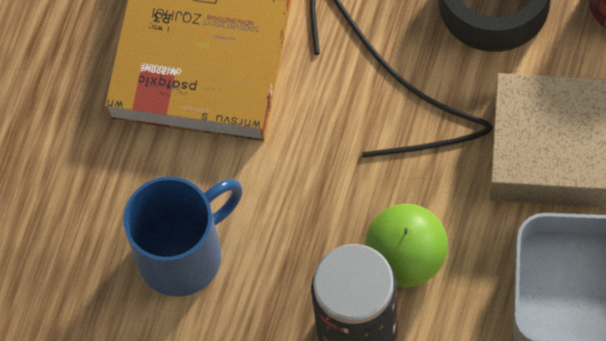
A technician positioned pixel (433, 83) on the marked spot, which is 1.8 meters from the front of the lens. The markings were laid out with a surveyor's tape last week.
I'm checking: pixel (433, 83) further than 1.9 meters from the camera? No
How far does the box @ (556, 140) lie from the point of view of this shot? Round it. 1.7 meters
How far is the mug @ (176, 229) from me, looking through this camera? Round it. 1.8 meters
